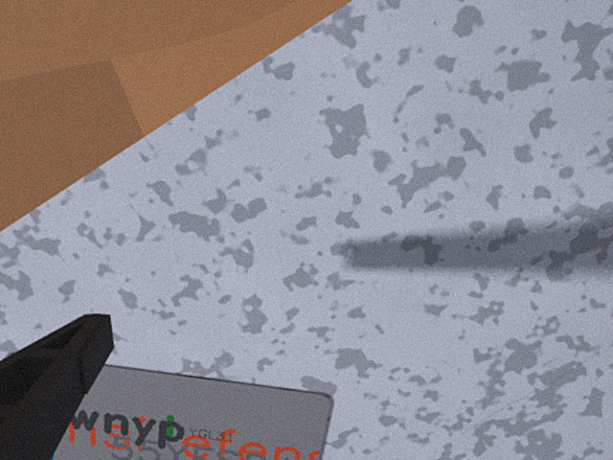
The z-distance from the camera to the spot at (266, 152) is 13.2cm.
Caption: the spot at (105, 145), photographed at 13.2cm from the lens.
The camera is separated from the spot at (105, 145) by 13.2cm.
